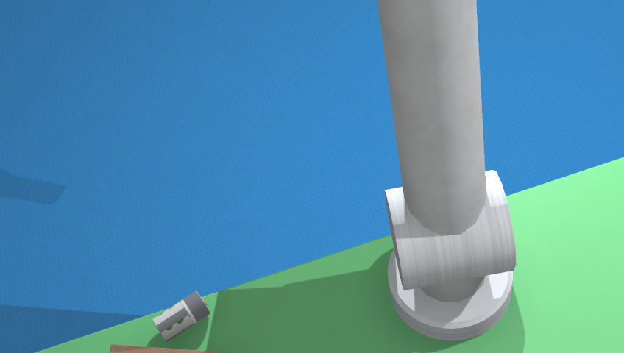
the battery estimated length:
4.9 cm.
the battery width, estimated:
2.5 cm.
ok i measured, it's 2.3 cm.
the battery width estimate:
2.3 cm.
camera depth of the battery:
81.1 cm.
